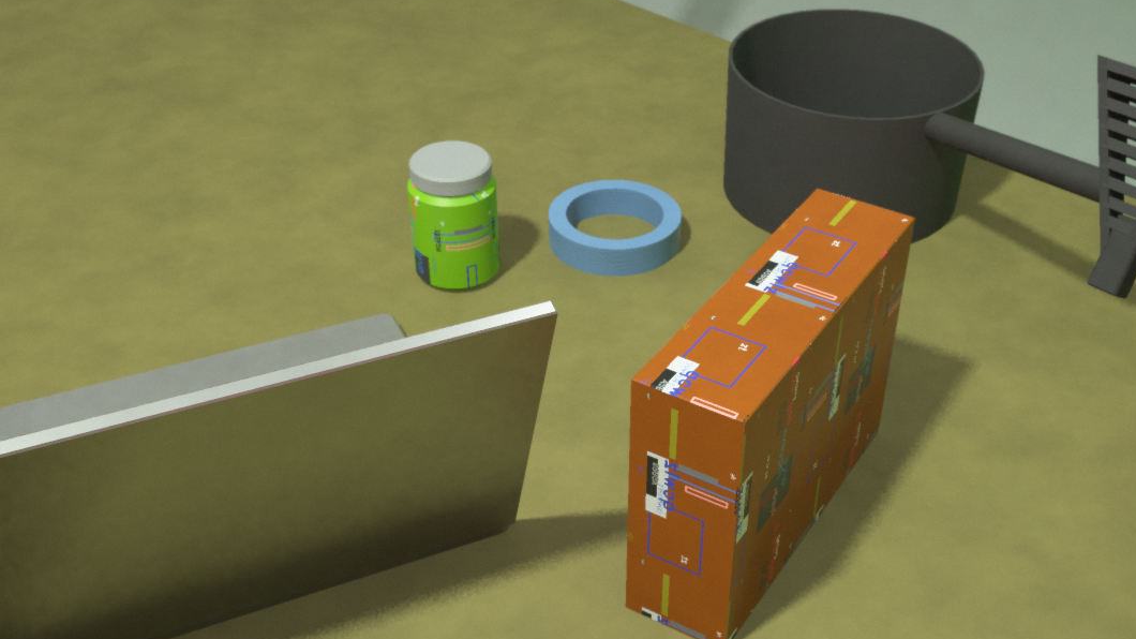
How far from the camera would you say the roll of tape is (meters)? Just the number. 1.016
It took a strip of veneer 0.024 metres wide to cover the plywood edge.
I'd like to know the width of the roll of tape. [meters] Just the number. 0.1
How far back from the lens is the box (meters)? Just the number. 0.659
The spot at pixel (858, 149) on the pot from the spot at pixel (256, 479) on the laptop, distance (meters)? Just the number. 0.545
